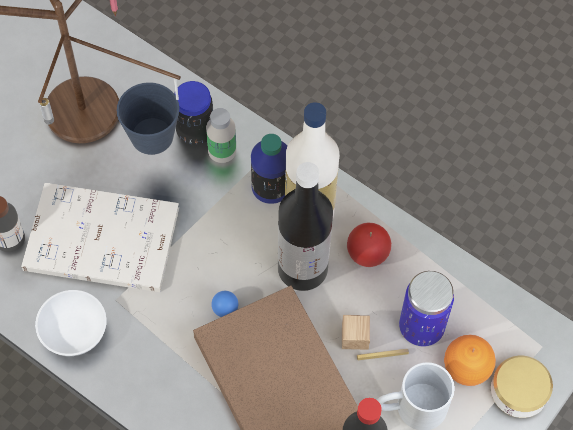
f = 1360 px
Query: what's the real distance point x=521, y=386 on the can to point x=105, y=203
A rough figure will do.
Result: 0.7 metres.
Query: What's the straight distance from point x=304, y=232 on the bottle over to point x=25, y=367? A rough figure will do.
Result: 1.1 metres.
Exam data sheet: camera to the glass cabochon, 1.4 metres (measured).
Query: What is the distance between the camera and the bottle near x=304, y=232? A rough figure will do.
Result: 1.9 metres.
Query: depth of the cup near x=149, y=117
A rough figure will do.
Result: 2.1 metres.
